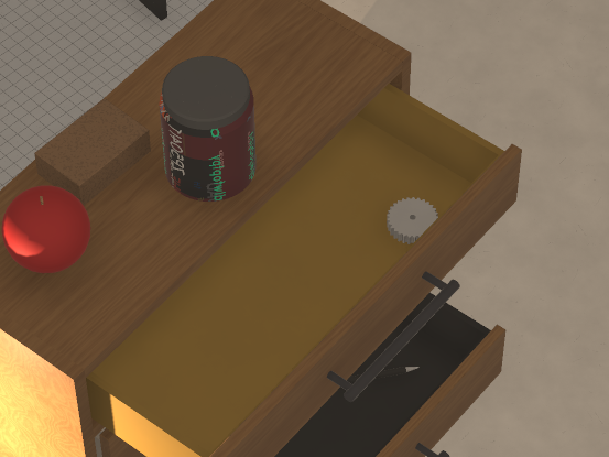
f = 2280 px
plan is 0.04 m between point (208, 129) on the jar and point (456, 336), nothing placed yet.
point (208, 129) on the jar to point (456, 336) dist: 0.55 m.
